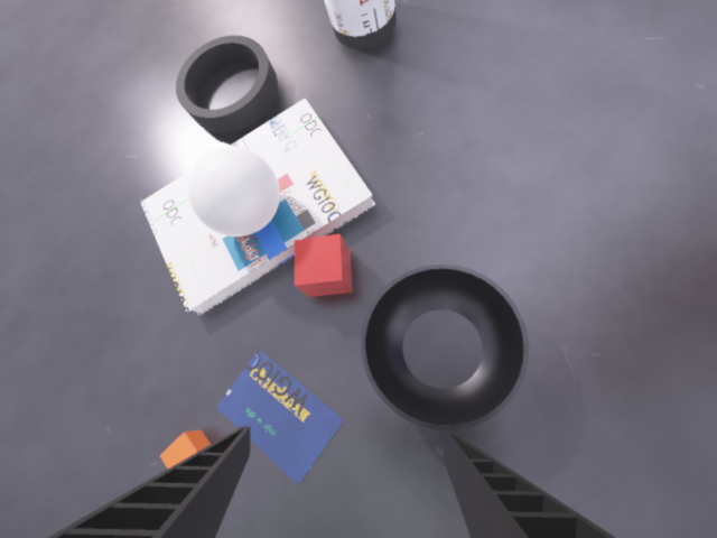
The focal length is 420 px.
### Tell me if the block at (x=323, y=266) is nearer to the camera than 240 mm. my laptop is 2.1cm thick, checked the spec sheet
No

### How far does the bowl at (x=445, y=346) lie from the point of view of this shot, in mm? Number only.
298

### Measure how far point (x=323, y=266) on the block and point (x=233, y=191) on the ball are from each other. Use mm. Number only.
80

